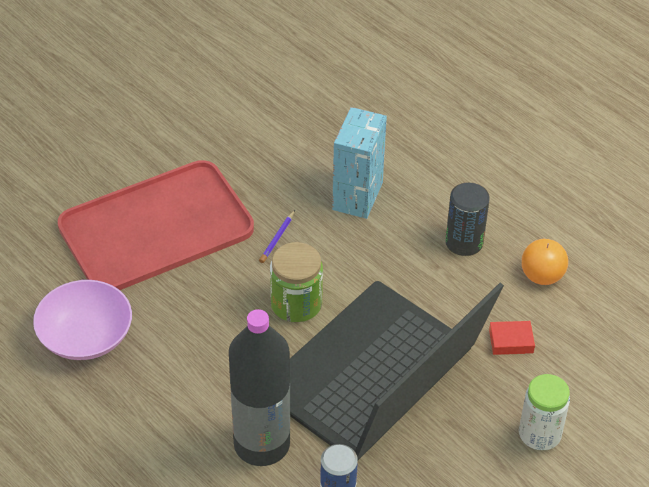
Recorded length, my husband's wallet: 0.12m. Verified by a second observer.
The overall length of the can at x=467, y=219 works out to 0.13m.
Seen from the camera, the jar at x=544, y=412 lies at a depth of 2.3m.
